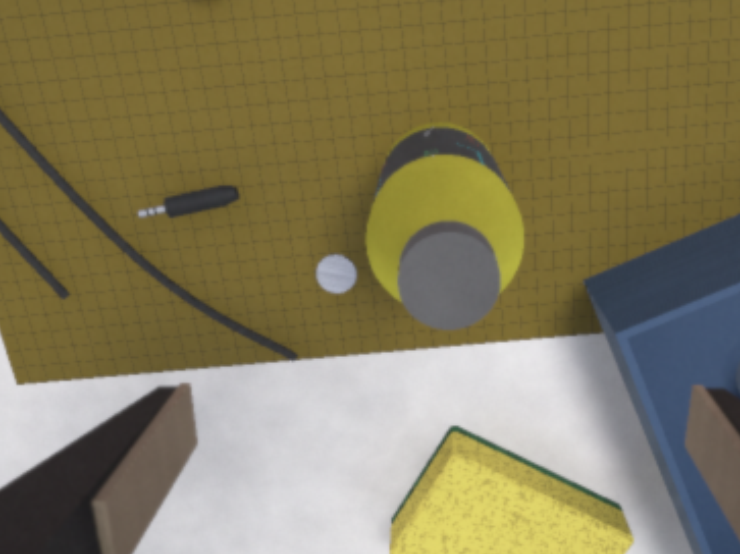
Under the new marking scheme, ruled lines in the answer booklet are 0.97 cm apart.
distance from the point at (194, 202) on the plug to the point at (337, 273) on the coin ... 7.2 cm.
